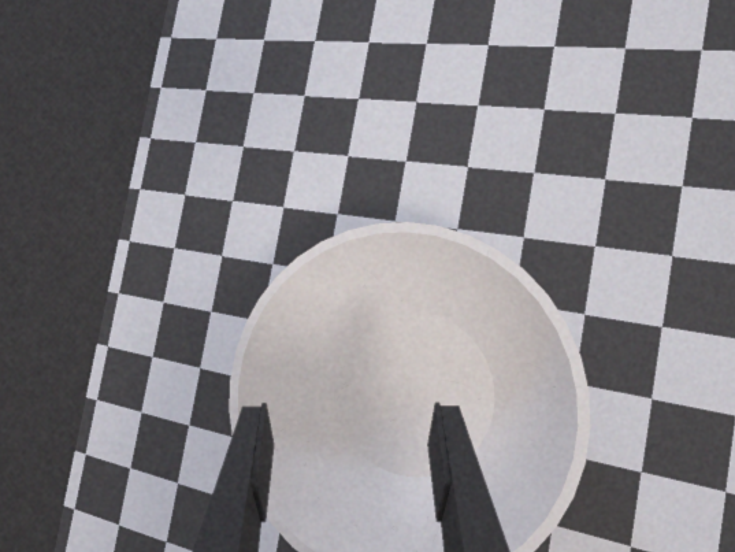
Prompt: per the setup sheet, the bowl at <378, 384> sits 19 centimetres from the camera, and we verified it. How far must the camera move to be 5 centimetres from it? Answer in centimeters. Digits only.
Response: 14

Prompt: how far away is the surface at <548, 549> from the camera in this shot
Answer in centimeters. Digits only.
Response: 17.5

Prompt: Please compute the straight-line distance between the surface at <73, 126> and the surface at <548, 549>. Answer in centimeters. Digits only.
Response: 25.3

